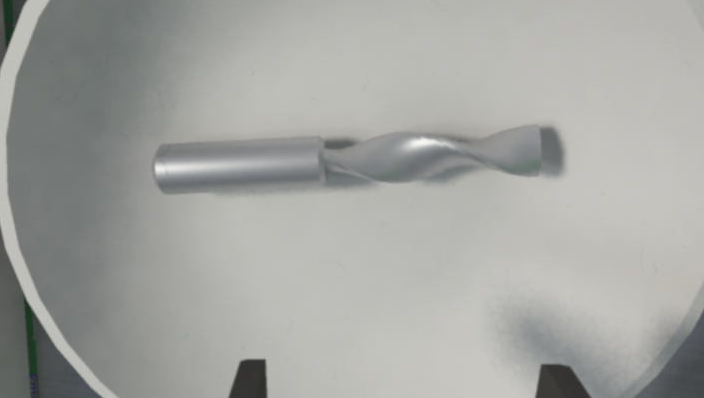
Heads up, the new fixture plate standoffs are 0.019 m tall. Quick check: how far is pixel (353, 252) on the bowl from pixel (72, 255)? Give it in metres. 0.067 m
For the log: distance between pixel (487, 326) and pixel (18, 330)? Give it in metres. 0.131 m
